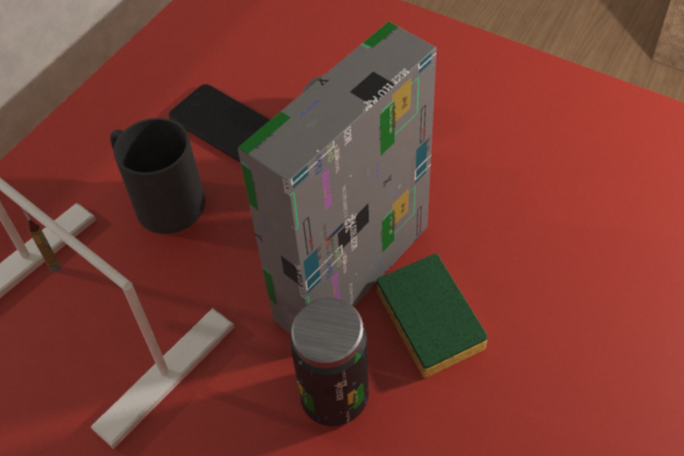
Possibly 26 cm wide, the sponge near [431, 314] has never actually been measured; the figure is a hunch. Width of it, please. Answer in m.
0.077 metres.
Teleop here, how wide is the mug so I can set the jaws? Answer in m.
0.077 metres.
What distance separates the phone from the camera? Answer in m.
1.108 metres.
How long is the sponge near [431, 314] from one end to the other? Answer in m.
0.116 metres.
